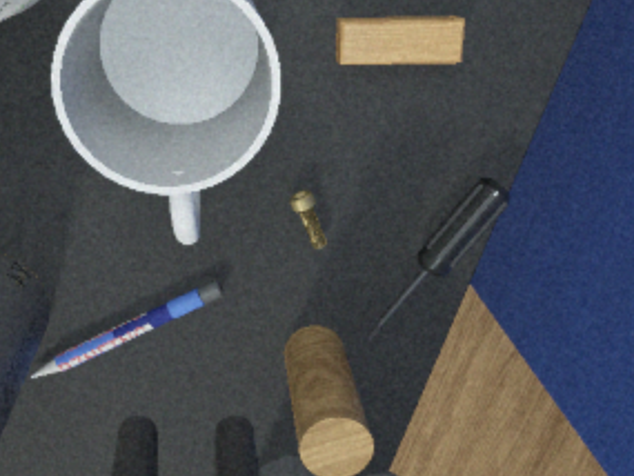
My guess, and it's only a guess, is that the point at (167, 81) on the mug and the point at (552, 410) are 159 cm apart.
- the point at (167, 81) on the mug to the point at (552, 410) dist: 123 cm.
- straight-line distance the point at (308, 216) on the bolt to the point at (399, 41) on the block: 10 cm.
